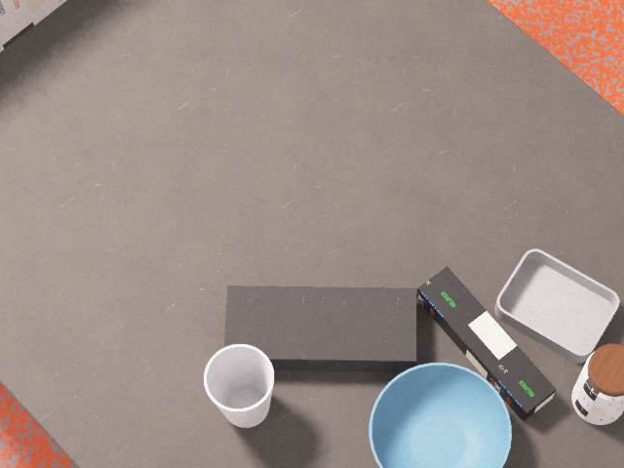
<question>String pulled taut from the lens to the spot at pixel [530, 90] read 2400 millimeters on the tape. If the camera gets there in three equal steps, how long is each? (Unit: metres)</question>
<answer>It works out to 0.8 m.</answer>
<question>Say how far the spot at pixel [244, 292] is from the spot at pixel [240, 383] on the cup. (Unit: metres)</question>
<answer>I get 0.14 m.</answer>
